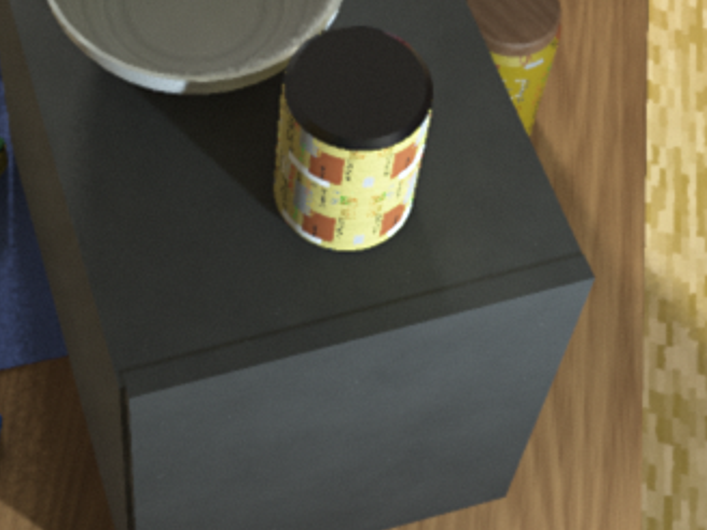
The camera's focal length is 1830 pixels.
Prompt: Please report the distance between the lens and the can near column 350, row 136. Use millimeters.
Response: 884mm

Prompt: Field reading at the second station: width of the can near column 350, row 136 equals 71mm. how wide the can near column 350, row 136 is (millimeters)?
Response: 71mm

